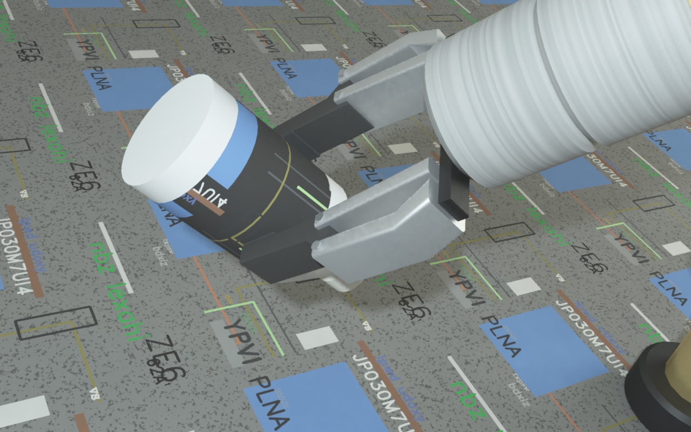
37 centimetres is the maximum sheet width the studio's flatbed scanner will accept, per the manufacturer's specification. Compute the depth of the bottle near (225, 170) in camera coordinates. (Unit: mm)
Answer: Approximately 352 mm
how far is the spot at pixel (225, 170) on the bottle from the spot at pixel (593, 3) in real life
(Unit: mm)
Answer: Approximately 168 mm
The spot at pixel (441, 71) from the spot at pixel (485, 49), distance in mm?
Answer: Approximately 20 mm
